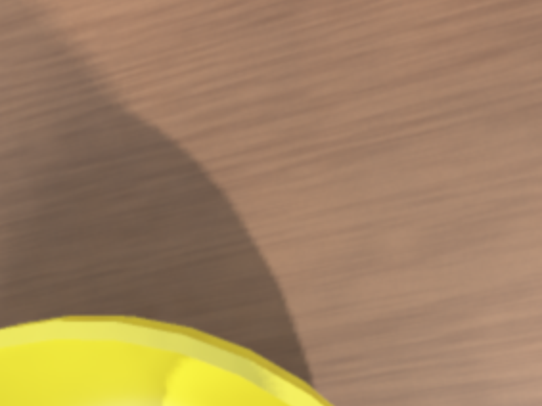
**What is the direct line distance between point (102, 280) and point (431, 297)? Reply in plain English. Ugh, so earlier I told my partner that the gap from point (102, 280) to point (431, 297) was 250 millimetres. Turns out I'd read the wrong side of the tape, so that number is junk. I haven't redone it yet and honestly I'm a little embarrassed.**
Estimated: 73 millimetres.

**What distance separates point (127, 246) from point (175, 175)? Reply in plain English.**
Just about 20 millimetres.

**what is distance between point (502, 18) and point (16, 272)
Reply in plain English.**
I'd say 118 millimetres.

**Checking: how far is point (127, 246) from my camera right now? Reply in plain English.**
It's about 175 millimetres away.

